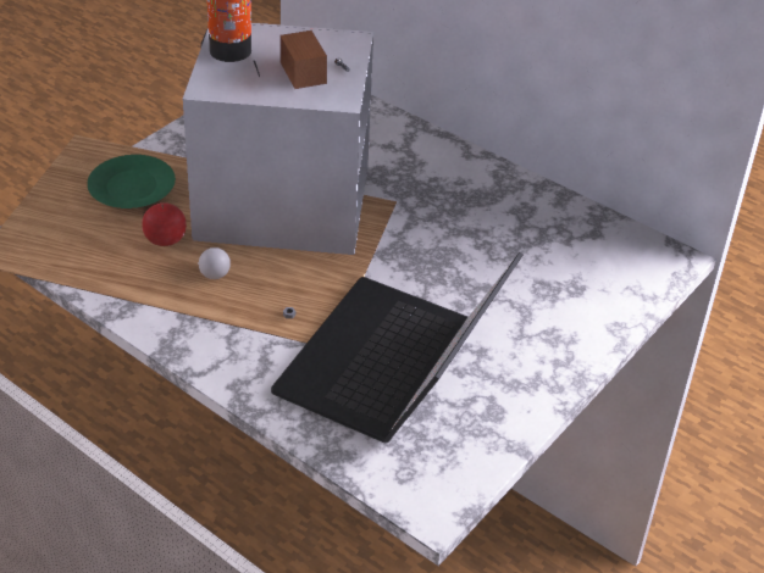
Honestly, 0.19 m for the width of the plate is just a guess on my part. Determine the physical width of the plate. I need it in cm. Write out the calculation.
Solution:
Distance ≈ 250.9 cm
Edges: (87, 181), (173, 181)
Size in the image = 173 − 87 = 86 px
Focal length ≈ 1280 px
Real size = distance × size in the image ÷ focal length = 250.9 × 86 ÷ 1280 = 16.9 cm
